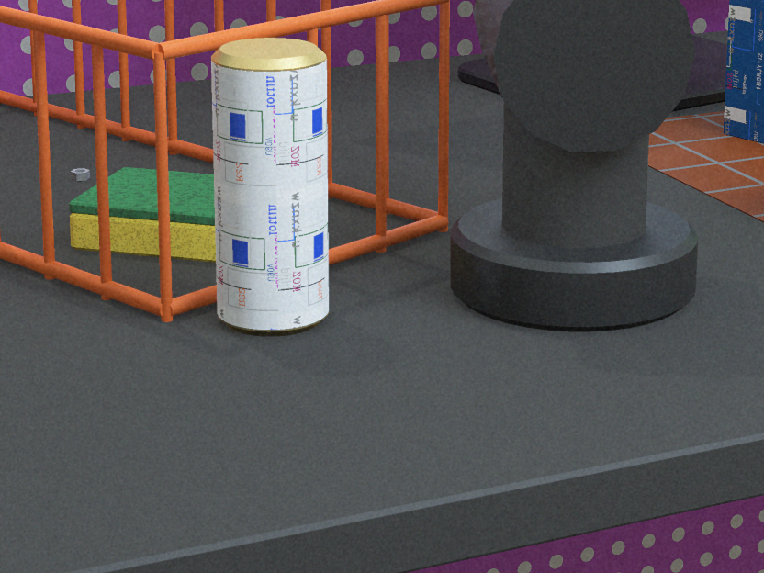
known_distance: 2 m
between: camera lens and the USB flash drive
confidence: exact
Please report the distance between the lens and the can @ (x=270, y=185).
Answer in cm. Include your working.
Actual span ≈ 14.0 cm
Edges: (268, 38), (271, 336)
Span in pixels = √((271 − 268)² + (336 − 38)²) = 298 px
Focal length ≈ 2050 px
Distance from the camera = focal length × actual span / span in pixels = 2050 × 14.0 / 298 = 96.3 cm
